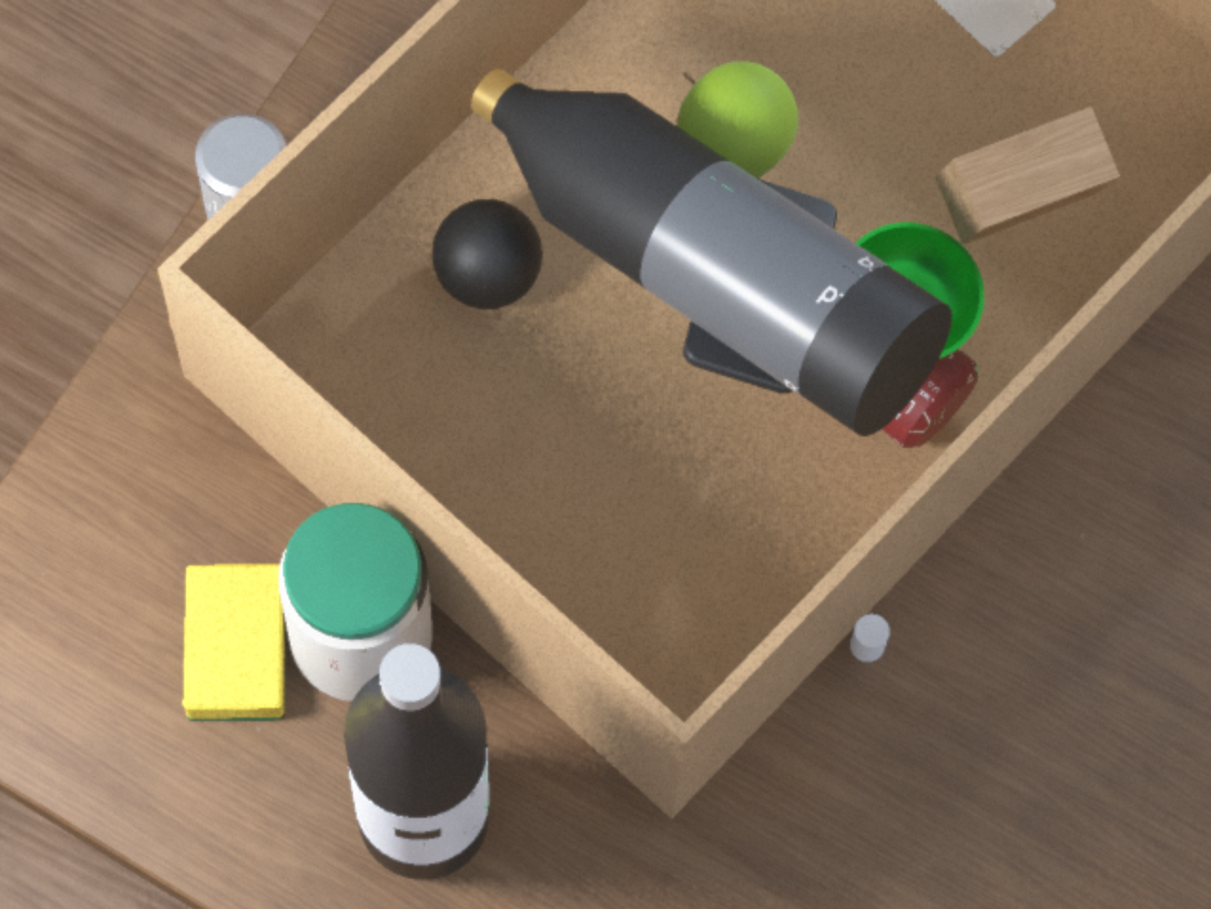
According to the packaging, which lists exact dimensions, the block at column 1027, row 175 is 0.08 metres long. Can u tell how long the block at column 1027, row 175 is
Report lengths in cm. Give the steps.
Physical span = 8.0 cm (from the question)
Answer: 8.0 cm
